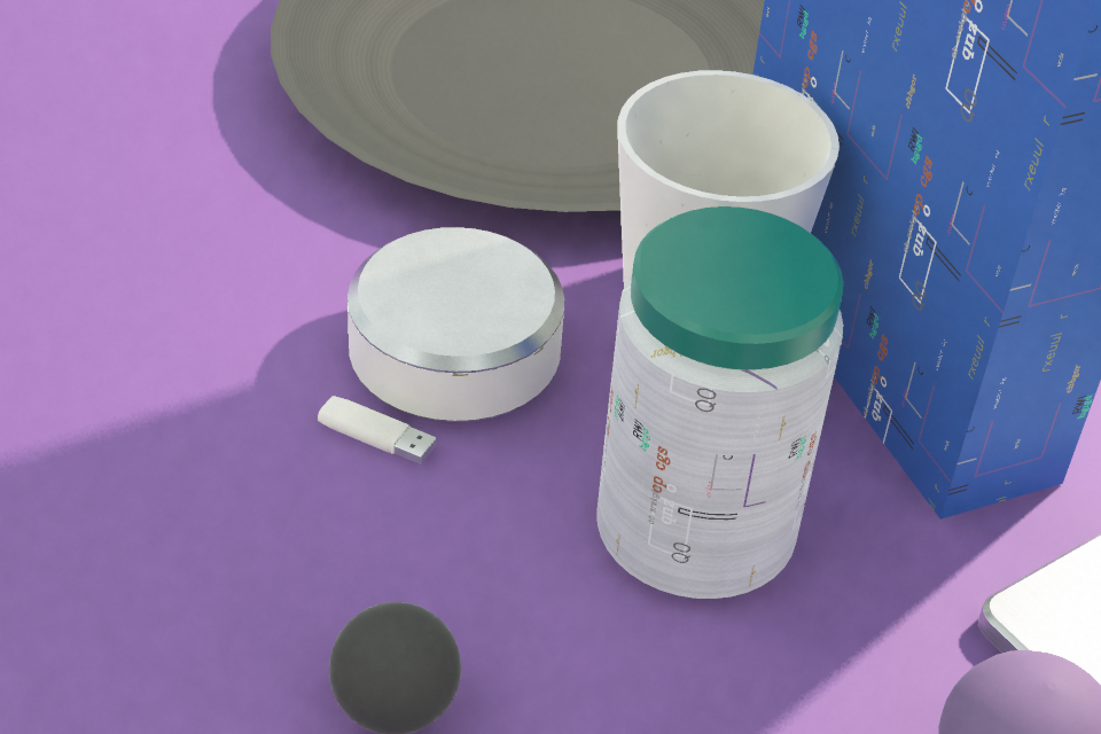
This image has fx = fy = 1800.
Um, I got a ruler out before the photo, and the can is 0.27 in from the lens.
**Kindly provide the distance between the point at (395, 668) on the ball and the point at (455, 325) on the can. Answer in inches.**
approx. 6.6 in

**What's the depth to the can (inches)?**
About 27.1 in, going by the photo. Is 0.27 in a typo?

